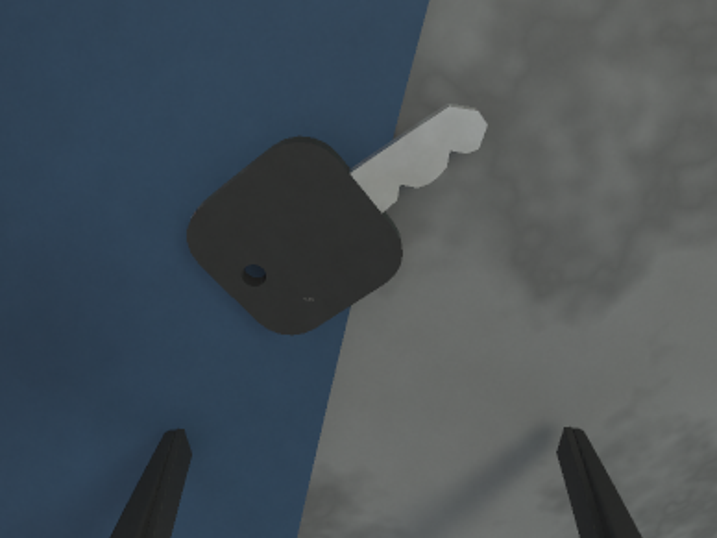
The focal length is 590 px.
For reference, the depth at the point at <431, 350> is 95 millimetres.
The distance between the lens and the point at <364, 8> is 68 millimetres.
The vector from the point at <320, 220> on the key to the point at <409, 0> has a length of 31 millimetres.
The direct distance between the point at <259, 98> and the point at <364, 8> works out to 17 millimetres.
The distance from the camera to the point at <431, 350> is 95 millimetres.
